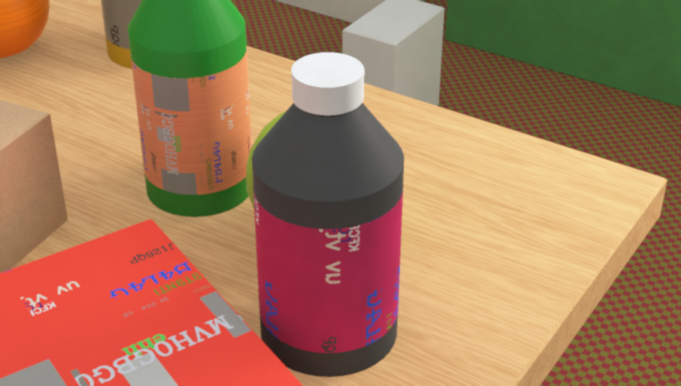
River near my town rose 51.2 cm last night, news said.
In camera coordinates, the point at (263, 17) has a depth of 281.4 cm.
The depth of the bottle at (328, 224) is 46.7 cm.
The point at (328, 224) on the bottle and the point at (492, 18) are 220.7 cm apart.
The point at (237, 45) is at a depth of 57.8 cm.
